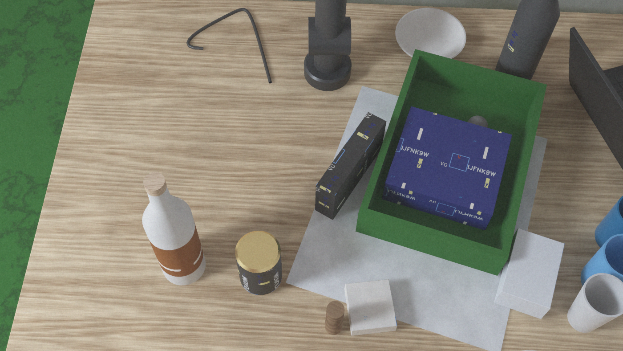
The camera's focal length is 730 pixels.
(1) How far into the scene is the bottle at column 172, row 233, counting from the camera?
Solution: Along the camera's viewing axis, the bottle at column 172, row 233 is 109.2 cm out.
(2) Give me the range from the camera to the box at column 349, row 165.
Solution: The range from the camera to the box at column 349, row 165 is 127.1 cm.
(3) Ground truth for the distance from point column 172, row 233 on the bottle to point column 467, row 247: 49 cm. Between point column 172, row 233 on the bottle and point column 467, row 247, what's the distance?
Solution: Measured point to point, point column 172, row 233 on the bottle and point column 467, row 247 are 49 cm apart.
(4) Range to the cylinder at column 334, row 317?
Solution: The cylinder at column 334, row 317 sits 114.5 cm from the camera.
